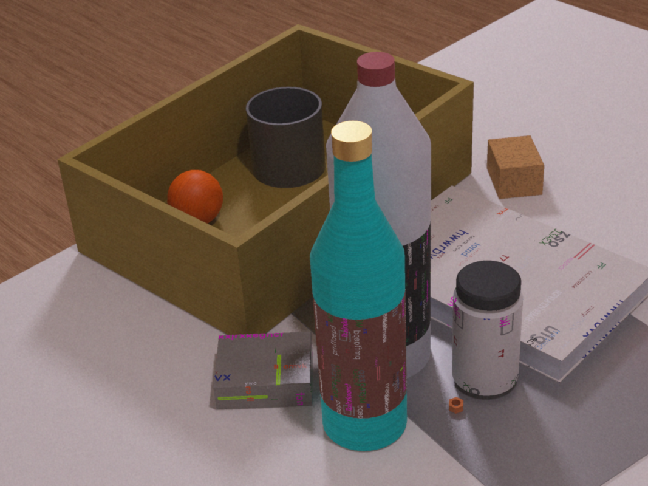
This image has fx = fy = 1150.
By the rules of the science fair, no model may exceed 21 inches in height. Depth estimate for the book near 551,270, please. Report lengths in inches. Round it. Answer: 45 inches
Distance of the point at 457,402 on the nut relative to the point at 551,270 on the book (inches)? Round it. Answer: 8 inches
